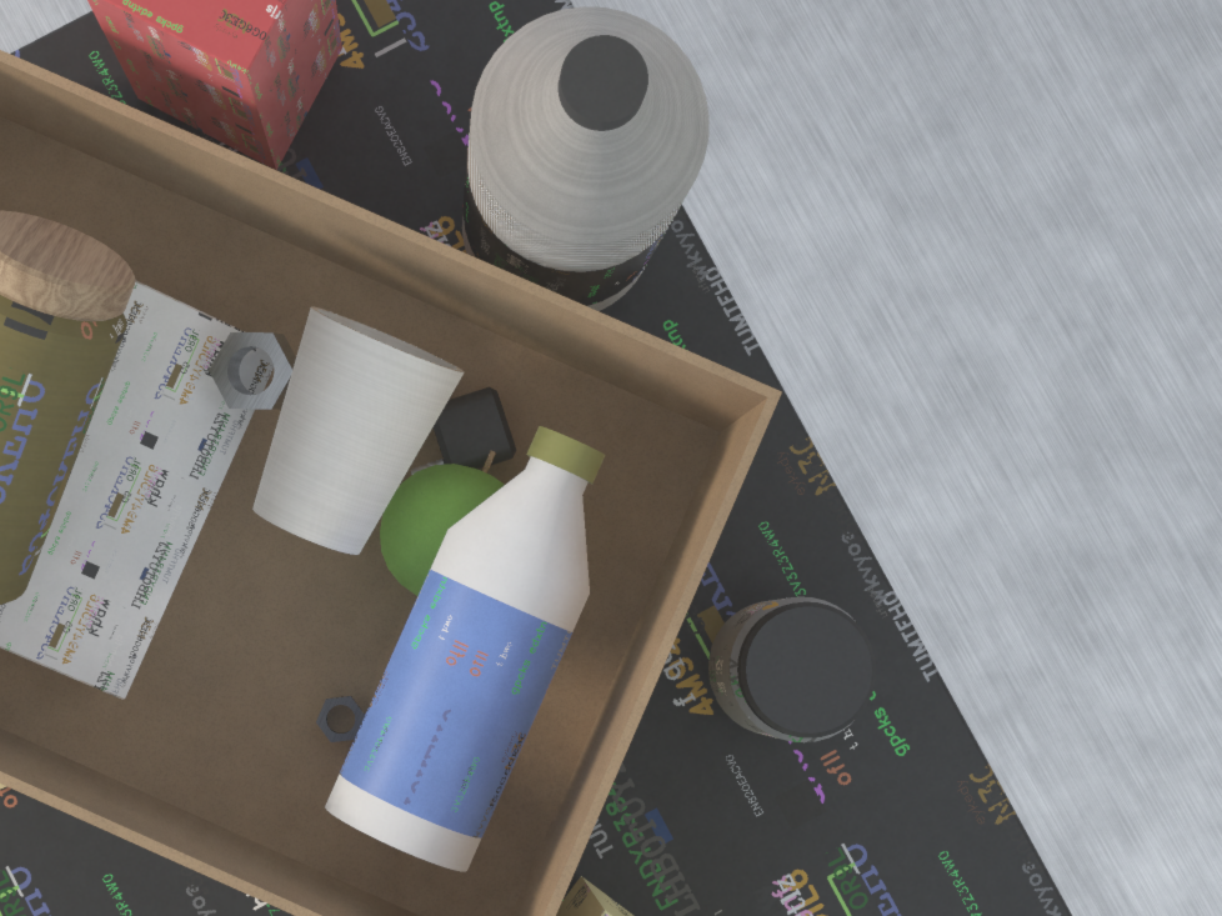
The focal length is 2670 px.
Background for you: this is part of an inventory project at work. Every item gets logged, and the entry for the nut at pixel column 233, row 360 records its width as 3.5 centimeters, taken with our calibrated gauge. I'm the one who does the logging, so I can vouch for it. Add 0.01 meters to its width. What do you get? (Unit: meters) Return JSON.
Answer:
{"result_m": 0.045}
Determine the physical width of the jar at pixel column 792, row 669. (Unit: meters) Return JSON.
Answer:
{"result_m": 0.058}
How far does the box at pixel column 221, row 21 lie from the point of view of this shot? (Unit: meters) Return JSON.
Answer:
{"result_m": 1.017}
